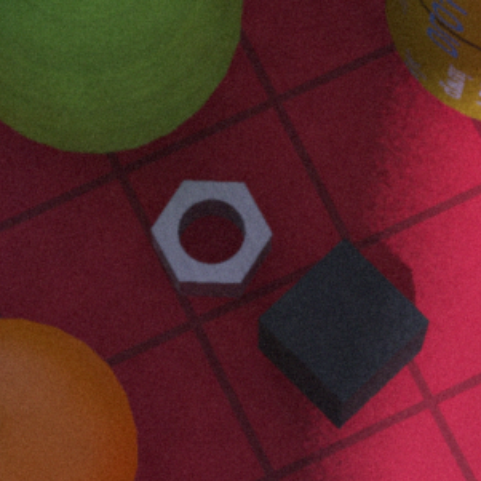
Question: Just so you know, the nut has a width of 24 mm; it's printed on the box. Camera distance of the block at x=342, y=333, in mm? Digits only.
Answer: 479

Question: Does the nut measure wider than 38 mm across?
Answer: no

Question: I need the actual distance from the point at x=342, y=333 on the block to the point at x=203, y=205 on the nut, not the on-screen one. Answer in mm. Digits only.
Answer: 45

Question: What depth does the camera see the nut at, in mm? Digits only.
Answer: 502

